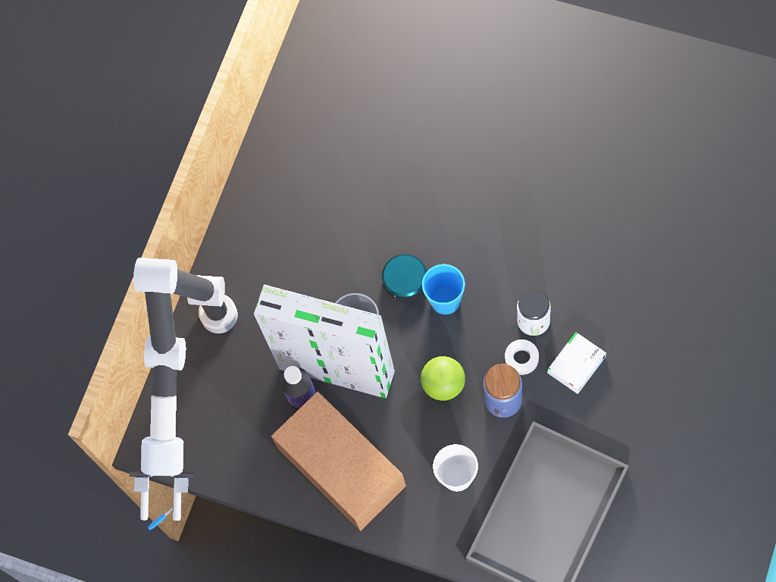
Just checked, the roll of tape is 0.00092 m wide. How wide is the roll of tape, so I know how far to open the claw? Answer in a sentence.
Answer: That 0.00092 m doesn't fit this picture. I'd estimate 0.06 m.
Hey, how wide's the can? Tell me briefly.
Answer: roughly 0.08 m
